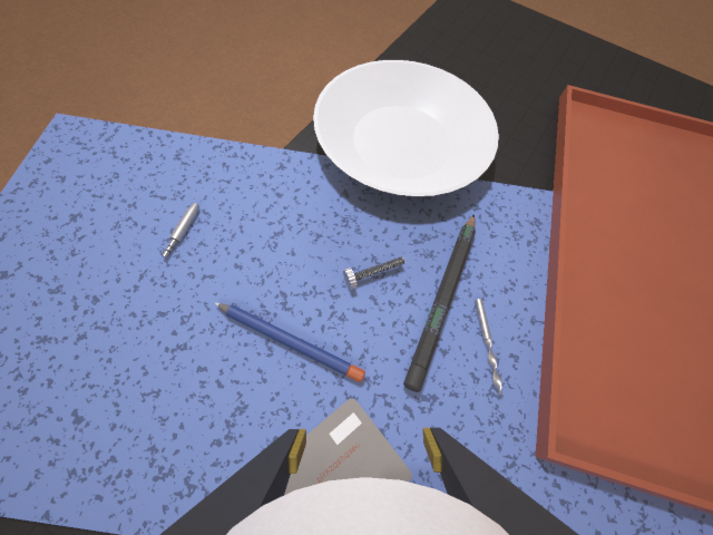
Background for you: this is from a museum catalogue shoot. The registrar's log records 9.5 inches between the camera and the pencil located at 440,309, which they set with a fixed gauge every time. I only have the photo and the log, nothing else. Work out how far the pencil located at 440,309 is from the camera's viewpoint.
9.5 inches.

